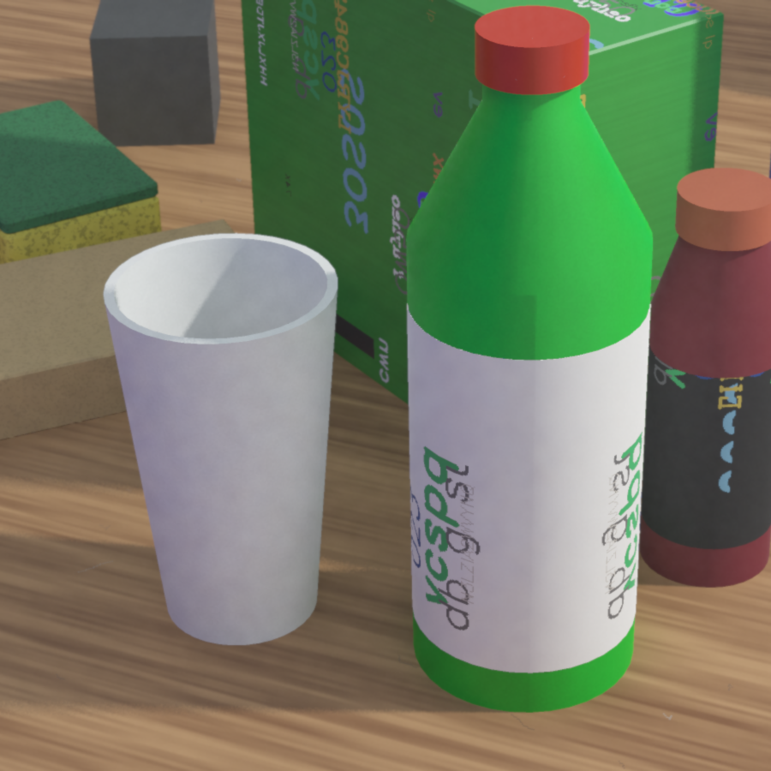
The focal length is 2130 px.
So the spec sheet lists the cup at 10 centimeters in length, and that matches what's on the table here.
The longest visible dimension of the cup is 10 centimeters.
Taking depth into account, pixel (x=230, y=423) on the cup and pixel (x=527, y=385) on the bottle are 7 centimeters apart.
